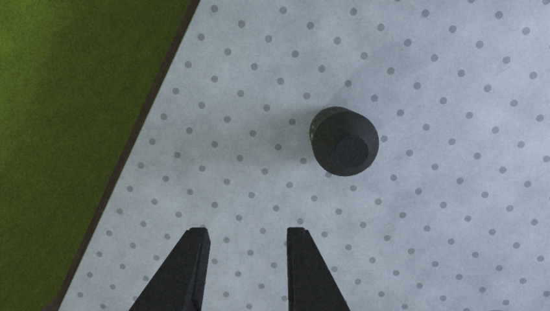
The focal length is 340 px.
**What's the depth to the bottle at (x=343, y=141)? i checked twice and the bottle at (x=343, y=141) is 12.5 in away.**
12.5 in.

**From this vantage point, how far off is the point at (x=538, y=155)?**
17.6 in.

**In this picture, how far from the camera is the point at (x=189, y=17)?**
44.3 in.

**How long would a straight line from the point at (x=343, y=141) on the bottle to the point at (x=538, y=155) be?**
12.2 in.

